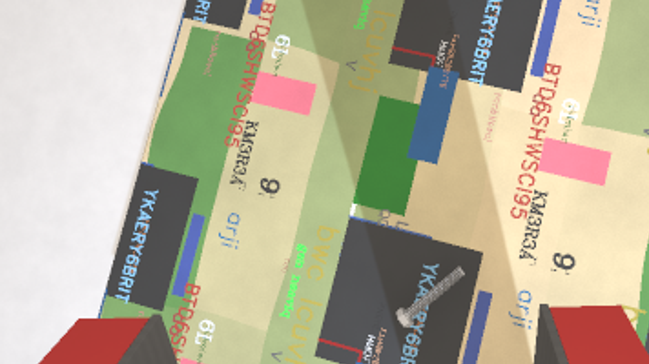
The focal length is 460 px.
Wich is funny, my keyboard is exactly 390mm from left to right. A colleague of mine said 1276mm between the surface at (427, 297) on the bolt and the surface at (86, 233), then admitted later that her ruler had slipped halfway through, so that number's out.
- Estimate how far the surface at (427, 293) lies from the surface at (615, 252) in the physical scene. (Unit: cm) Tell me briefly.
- Around 10.4 centimeters.
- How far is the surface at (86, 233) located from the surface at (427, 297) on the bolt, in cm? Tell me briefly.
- Approximately 109.3 centimeters.
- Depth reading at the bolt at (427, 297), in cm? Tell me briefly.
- Roughly 24.9 centimeters from the viewpoint.
